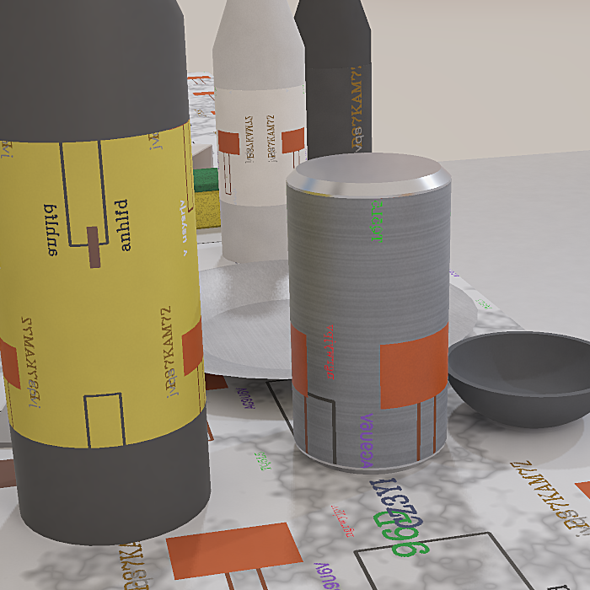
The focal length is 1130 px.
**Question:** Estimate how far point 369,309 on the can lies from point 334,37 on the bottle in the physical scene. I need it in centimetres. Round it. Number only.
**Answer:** 41

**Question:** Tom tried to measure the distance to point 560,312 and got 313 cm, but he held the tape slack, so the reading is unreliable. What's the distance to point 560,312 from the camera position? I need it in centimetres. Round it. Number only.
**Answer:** 336

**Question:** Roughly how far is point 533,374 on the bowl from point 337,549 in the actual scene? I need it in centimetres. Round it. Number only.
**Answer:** 17

